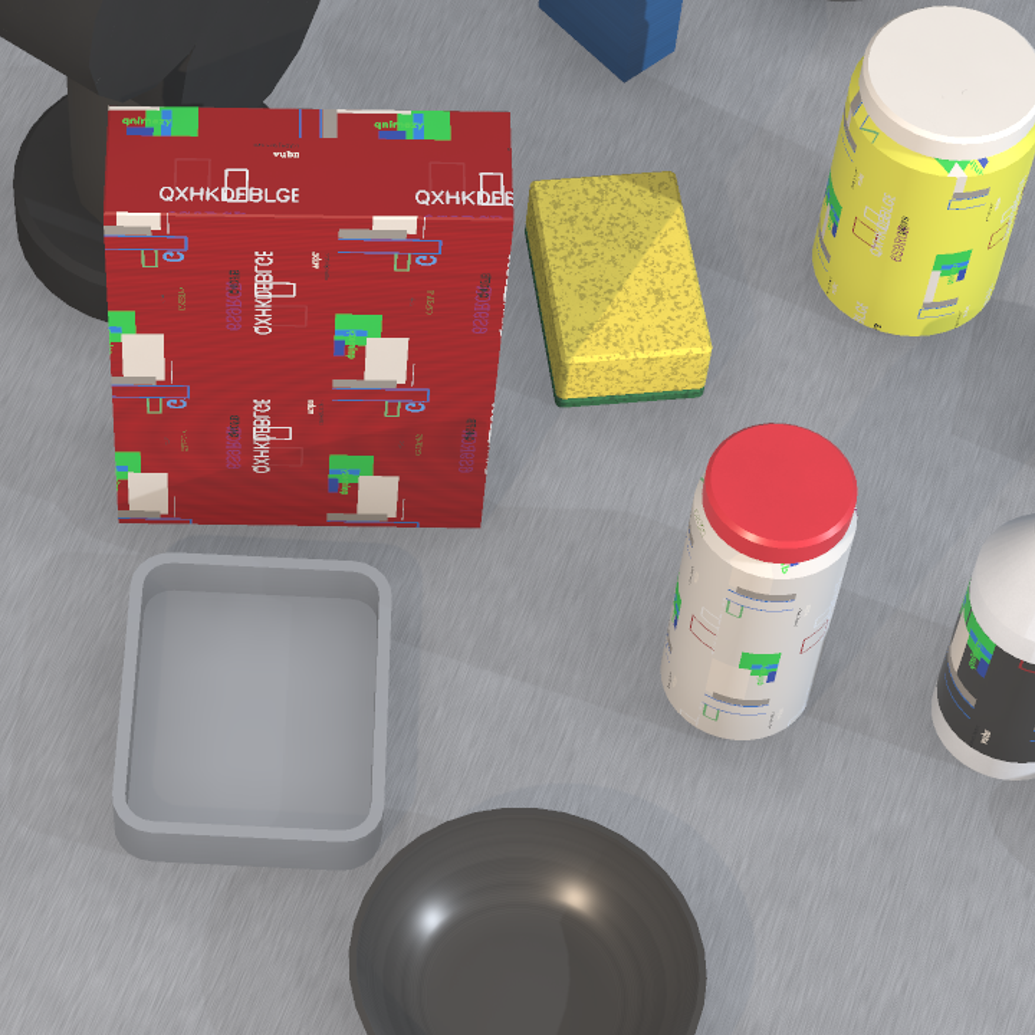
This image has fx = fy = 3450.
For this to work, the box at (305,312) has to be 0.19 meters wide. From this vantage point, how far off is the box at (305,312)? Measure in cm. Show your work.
True span: about 16.0 cm
Edges: (108, 314), (502, 320)
Span in the image = sqrt((502 - 108)^2 + (320 - 314)^2) = 394 px
Distance = focal length * true span / span in the image = 3450 * 16.0 / 394 = 140.1 cm
